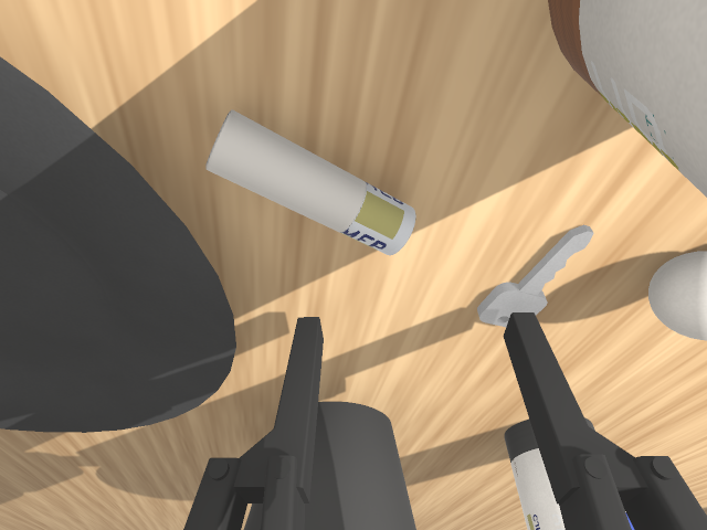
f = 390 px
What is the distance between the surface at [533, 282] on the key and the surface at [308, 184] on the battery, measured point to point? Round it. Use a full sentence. In the real scene, the surface at [533, 282] on the key and the surface at [308, 184] on the battery are separated by 0.08 m, point to point.
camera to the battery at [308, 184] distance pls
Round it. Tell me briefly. The scene depth at the battery at [308, 184] is 0.09 m.
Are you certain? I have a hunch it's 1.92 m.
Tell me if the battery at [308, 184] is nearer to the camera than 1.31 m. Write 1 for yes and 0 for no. 1
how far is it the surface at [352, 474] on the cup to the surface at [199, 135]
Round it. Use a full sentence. A string stretched from the surface at [352, 474] on the cup to the surface at [199, 135] would measure 0.15 m.
